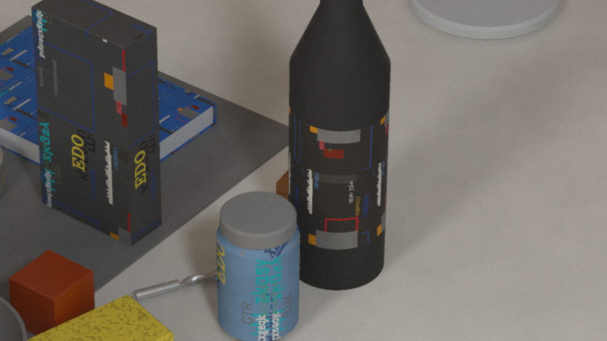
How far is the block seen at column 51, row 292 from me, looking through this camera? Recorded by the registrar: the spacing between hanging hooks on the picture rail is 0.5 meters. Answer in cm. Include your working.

Actual span ≈ 6.6 cm
Endpoints: (12, 306), (90, 270)
Span in pixels = √((90 - 12)² + (306 - 270)²) = 86 px
Focal length ≈ 2650 px
Depth = focal length × actual span / span in pixels = 2650 × 6.6 / 86 = 203.4 cm
